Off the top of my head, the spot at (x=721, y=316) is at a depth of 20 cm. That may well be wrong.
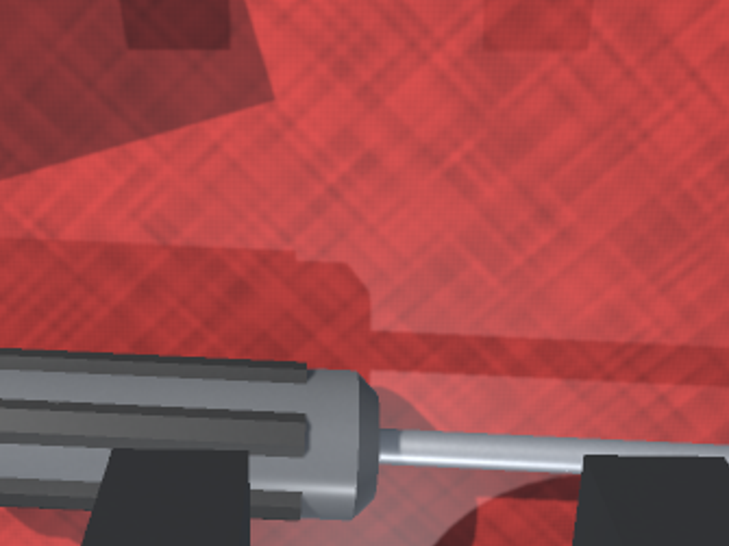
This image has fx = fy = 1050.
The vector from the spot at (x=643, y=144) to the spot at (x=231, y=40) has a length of 6 cm.
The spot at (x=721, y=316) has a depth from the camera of 15 cm.
